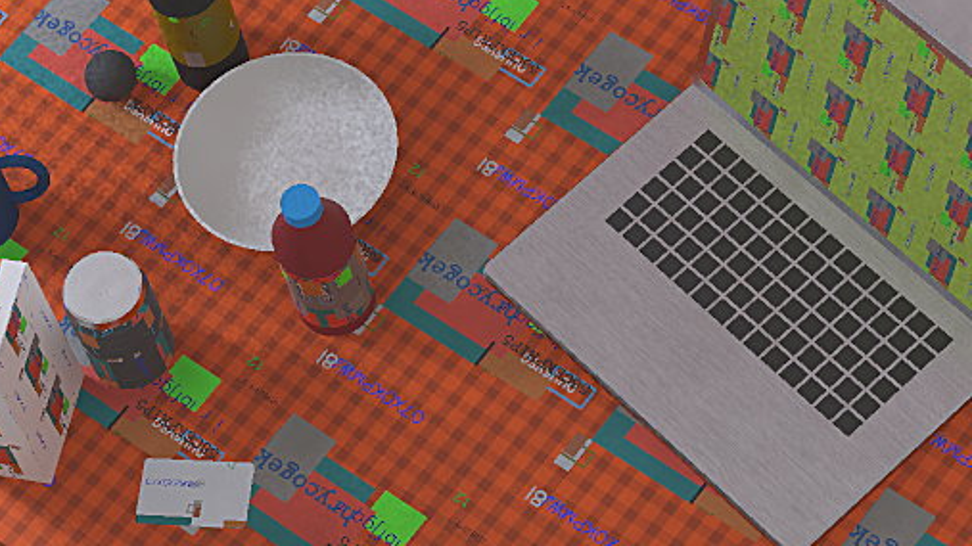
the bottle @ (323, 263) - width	0.06m
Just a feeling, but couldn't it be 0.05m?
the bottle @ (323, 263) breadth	0.06m
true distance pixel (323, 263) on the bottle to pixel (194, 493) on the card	0.21m
